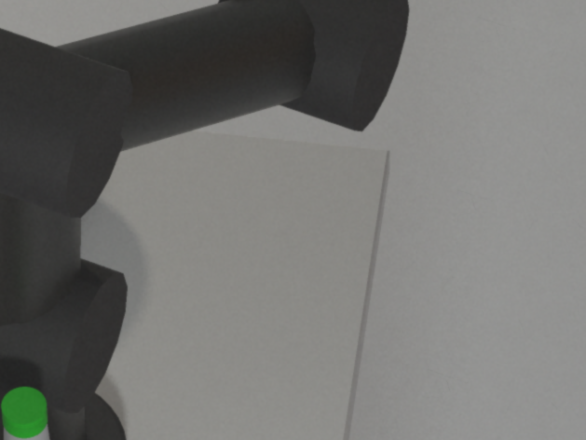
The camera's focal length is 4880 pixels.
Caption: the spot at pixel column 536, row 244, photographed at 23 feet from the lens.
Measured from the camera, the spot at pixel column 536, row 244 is 23 feet away.
